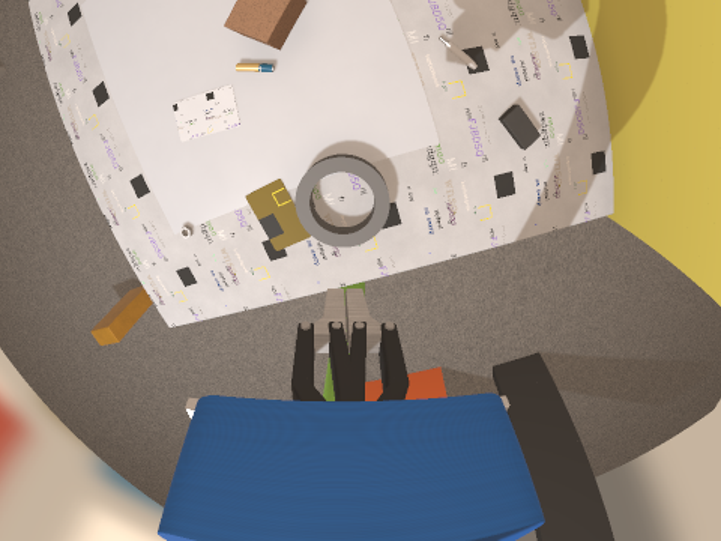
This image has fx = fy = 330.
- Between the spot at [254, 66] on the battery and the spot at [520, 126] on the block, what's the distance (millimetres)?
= 312
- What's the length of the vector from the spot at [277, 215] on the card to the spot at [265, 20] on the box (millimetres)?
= 237
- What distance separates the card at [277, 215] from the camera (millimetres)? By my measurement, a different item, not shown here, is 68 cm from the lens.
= 403
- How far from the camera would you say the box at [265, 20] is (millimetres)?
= 243
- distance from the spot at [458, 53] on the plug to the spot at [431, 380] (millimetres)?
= 1696
